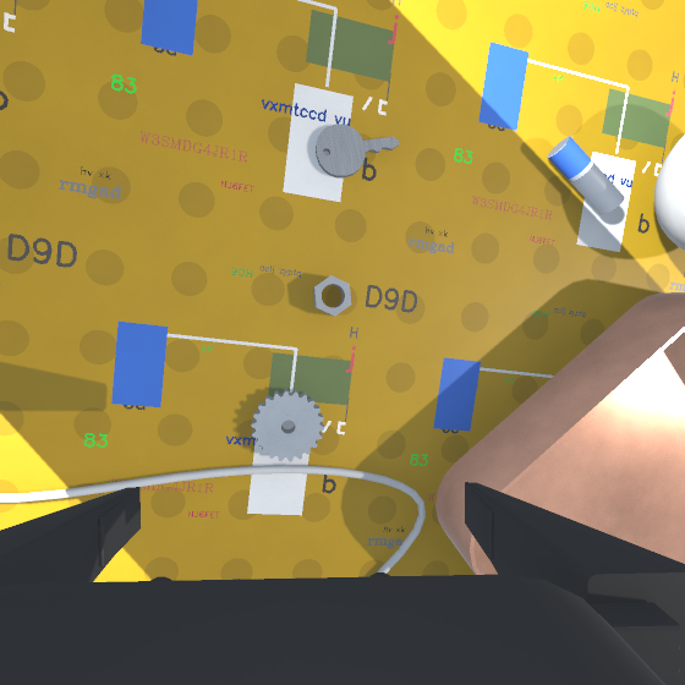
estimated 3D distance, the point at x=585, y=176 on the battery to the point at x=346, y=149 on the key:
0.14 m.
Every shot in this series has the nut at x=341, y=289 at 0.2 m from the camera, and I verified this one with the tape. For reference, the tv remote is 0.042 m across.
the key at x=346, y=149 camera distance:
0.197 m.
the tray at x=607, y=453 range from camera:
0.242 m.
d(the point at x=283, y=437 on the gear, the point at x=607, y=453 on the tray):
0.208 m.
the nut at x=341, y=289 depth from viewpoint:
0.2 m.
